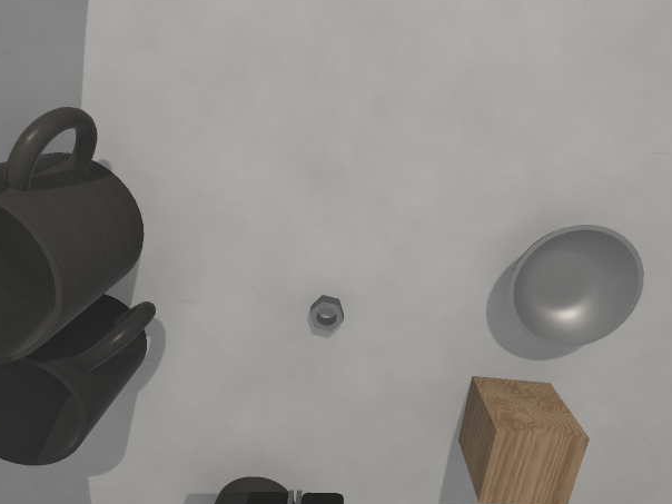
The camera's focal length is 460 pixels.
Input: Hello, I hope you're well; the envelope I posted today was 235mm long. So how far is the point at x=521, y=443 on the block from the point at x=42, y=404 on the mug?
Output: 289mm
